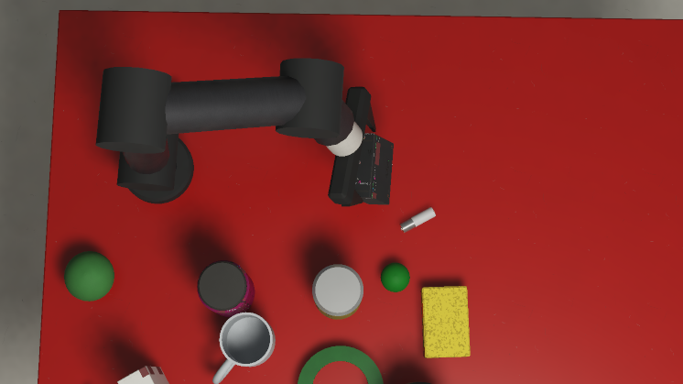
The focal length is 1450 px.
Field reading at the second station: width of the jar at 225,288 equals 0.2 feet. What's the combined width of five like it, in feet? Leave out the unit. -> 1
